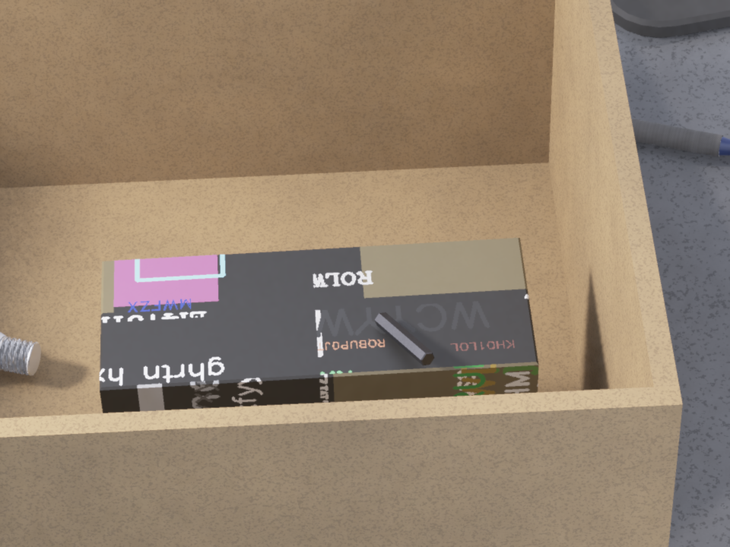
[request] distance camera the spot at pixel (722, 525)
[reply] approx. 96.5 centimetres
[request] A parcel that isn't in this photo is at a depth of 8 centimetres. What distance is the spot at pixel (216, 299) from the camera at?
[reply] approx. 92.1 centimetres
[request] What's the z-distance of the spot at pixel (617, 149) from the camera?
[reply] approx. 86.3 centimetres
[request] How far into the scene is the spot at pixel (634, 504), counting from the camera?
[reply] approx. 81.4 centimetres
